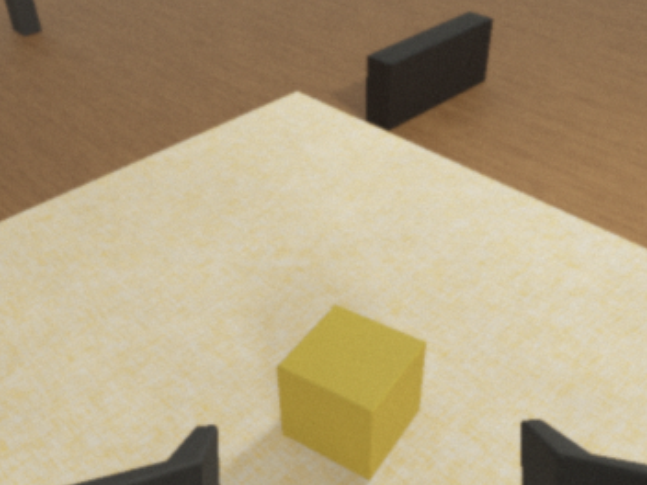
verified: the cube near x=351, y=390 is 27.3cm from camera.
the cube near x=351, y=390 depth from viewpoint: 27.3cm
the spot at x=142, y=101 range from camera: 199.2cm
